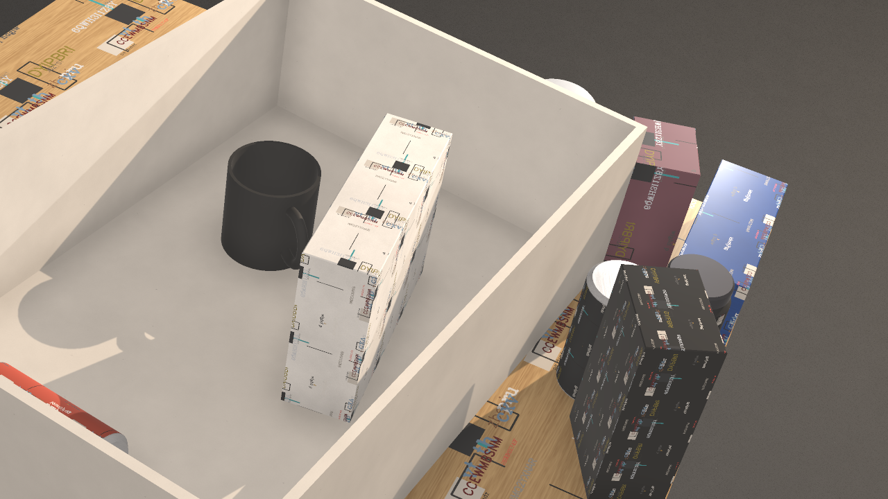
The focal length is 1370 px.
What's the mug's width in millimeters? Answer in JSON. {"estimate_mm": 83}
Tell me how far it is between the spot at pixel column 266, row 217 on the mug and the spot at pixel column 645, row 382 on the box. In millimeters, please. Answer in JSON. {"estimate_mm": 386}
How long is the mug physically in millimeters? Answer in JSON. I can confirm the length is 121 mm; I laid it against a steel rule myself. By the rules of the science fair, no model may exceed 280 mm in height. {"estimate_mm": 121}
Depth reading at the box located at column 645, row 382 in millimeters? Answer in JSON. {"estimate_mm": 1033}
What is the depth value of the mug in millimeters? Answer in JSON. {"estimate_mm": 1222}
